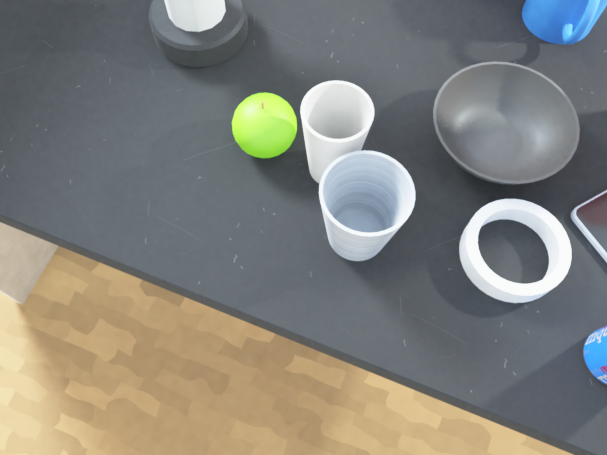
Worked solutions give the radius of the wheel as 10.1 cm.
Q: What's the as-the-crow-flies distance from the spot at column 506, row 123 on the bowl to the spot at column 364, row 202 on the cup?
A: 18.8 cm
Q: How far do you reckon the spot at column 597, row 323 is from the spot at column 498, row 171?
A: Estimated: 17.3 cm.
